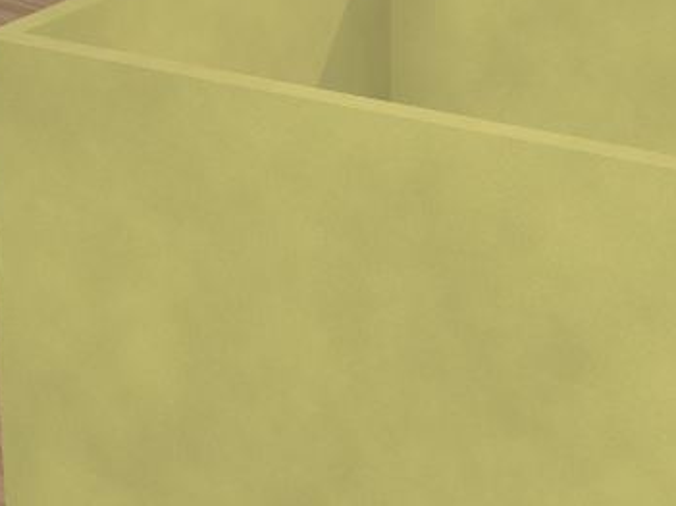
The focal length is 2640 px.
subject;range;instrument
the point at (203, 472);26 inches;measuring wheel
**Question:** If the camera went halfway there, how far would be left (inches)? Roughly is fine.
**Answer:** 13 inches

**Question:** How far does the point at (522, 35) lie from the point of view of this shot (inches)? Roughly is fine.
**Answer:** approx. 31 inches

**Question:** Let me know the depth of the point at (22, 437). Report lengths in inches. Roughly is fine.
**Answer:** approx. 27 inches

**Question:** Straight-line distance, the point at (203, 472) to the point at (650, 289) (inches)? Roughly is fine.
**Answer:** approx. 6 inches

